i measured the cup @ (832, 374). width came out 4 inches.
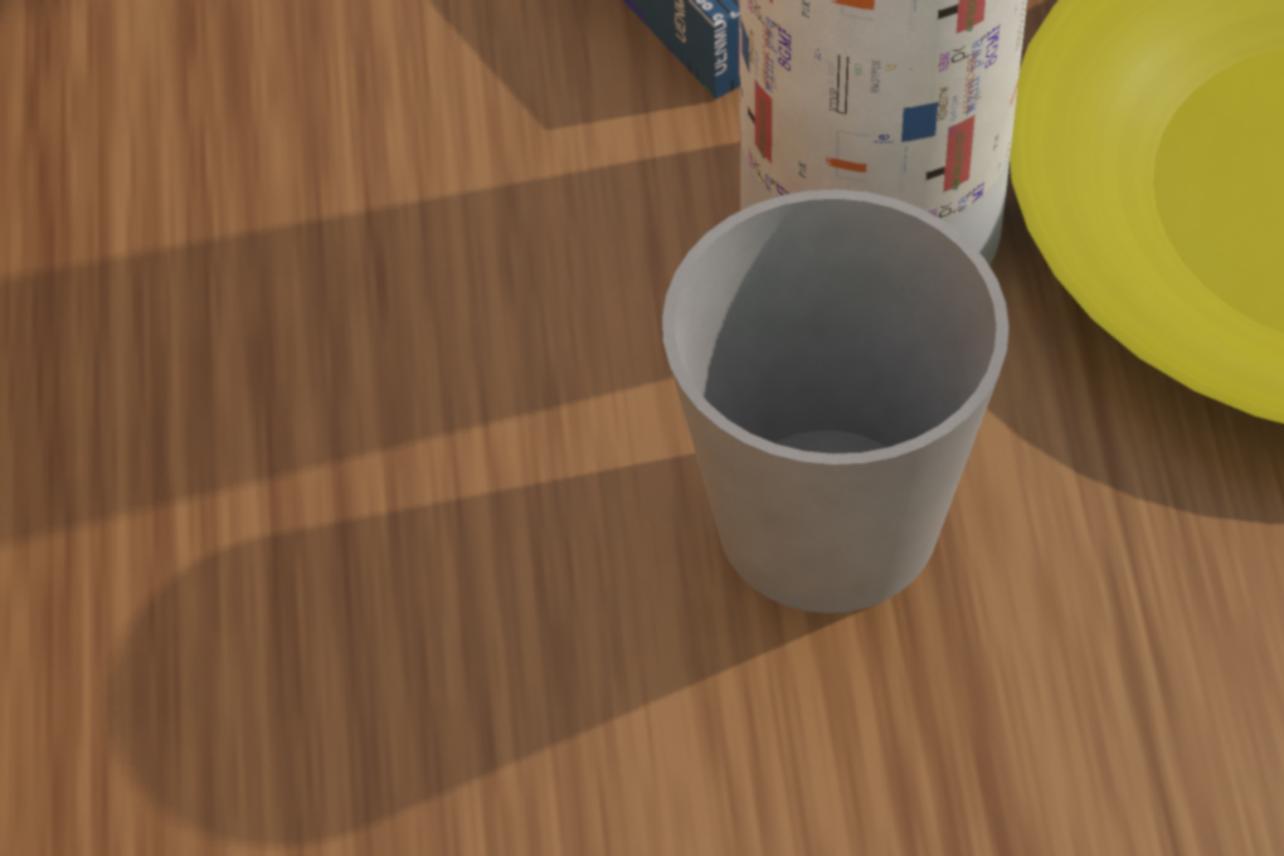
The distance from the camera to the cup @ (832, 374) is 40 inches.
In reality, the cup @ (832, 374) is 4 inches wide.
